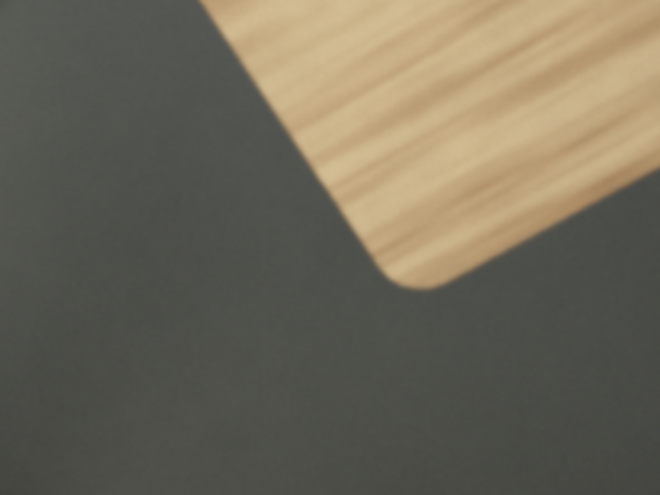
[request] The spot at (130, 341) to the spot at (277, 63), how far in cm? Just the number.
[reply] 9.8
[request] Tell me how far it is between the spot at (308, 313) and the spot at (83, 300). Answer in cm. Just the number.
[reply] 6.6
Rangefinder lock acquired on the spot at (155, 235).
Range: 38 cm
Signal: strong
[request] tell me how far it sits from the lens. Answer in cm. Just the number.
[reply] 38
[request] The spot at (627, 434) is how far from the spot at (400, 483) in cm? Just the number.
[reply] 7
